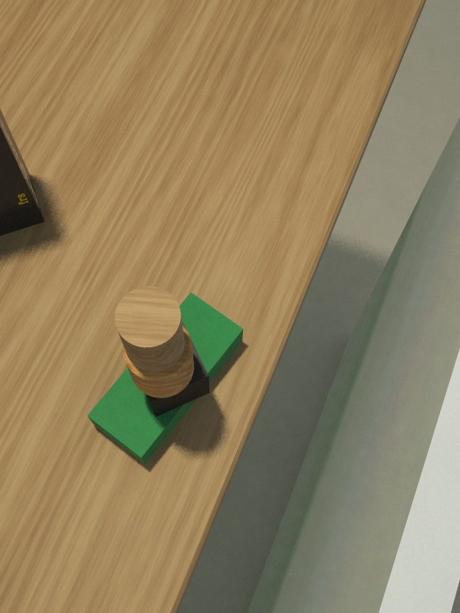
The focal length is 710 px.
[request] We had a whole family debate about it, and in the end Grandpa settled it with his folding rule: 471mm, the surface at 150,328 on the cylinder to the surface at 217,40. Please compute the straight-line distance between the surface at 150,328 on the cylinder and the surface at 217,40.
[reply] 471mm
